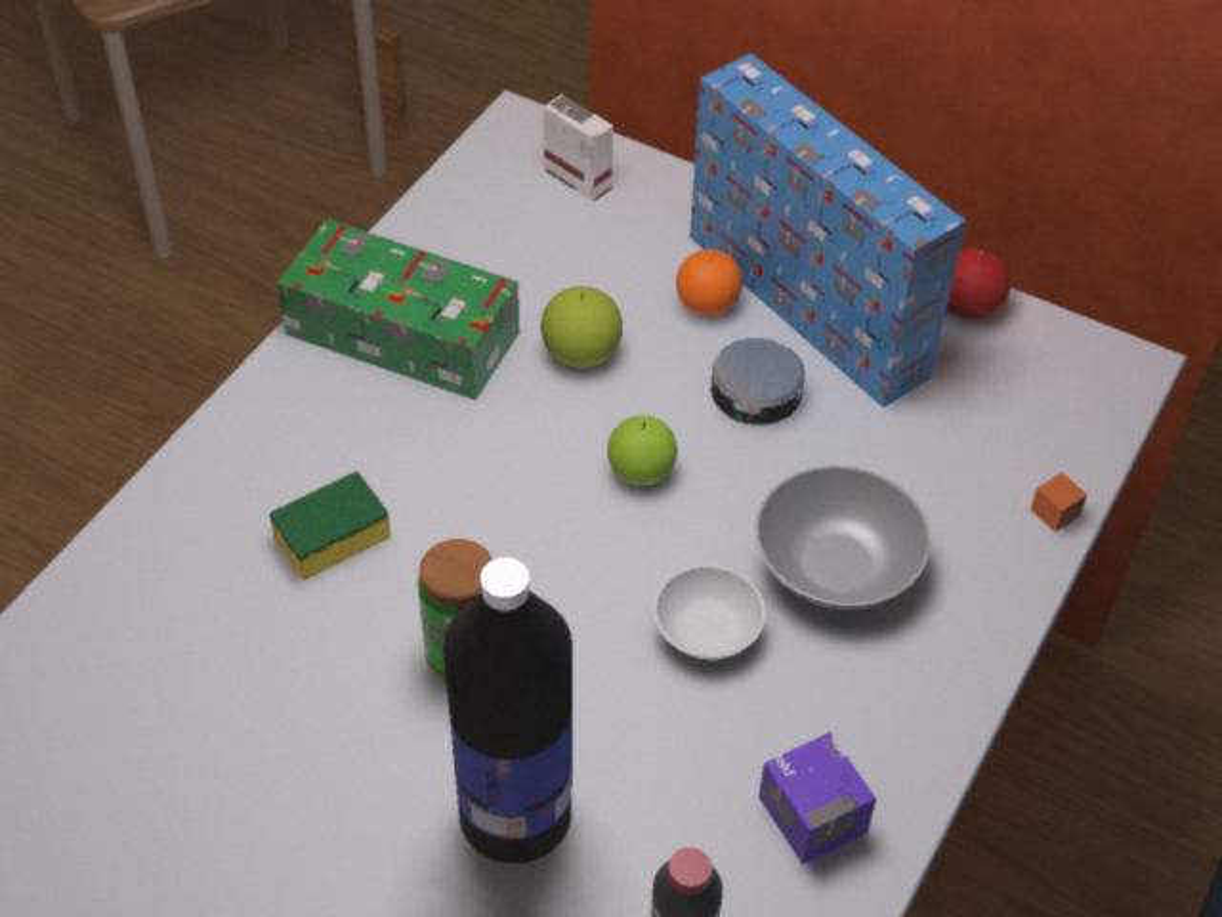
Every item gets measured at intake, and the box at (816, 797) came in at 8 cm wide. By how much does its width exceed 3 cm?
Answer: 5 cm
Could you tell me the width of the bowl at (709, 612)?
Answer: about 10 cm
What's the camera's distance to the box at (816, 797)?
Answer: about 144 cm
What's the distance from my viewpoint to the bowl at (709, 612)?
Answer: about 162 cm
